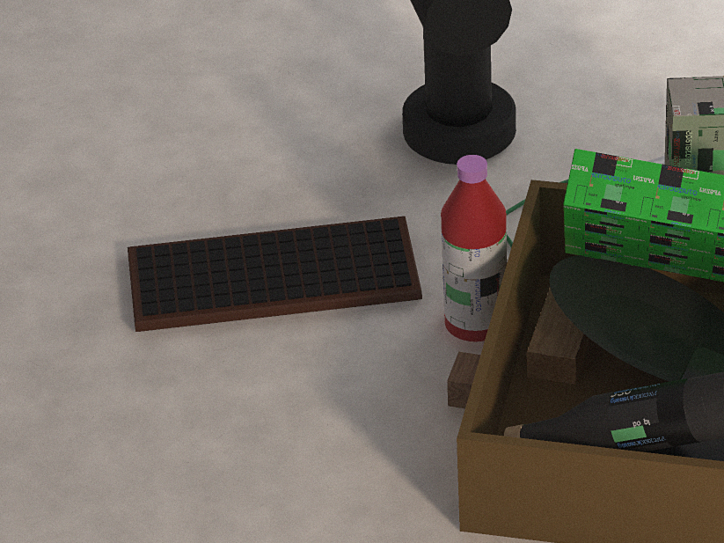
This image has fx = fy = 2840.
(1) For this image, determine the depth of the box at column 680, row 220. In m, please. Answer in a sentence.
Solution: Relative to the camera, the box at column 680, row 220 sits at a depth of 2.72 meters.
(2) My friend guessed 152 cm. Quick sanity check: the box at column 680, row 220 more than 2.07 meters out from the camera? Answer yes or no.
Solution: yes
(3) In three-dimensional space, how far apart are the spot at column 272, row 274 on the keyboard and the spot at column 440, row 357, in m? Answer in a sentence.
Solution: Taking depth into account, the spot at column 272, row 274 on the keyboard and the spot at column 440, row 357 are 0.21 meters apart.
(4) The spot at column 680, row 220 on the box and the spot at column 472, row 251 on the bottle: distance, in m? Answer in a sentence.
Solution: The distance from the spot at column 680, row 220 on the box to the spot at column 472, row 251 on the bottle is 0.24 meters.
